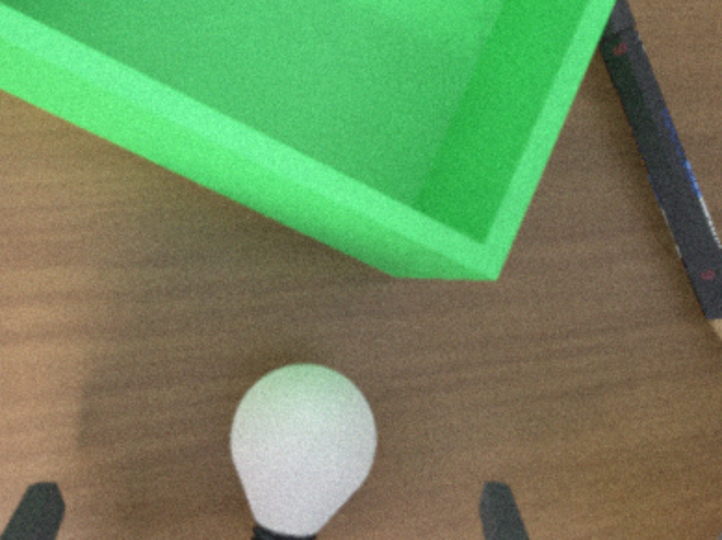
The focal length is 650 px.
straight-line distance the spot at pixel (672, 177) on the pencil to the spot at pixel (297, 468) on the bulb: 10 cm
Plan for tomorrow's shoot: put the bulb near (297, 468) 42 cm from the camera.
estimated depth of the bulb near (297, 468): 11 cm
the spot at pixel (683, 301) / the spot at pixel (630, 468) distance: 4 cm
